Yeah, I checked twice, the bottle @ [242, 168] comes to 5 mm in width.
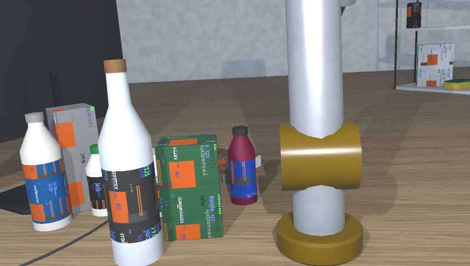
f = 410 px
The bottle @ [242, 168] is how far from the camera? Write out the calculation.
5 mm can't be right, so I'll go by the picture.
Physical size: about 5.0 cm
Edge pixels: (229, 166), (255, 164)
Size in pixels = sqrt((255 - 229)^2 + (166 - 164)^2) = 26 px
Depth = focal length * physical size / size in pixels = 410 * 5.0 / 26 = 78.8 cm
